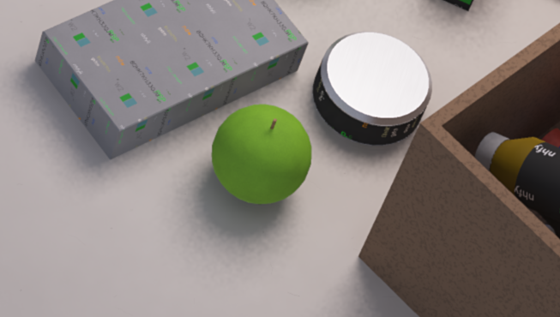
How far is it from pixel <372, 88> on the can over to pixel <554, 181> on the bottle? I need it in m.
0.22
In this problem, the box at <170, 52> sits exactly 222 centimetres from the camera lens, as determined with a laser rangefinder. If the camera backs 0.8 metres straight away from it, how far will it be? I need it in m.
3.02
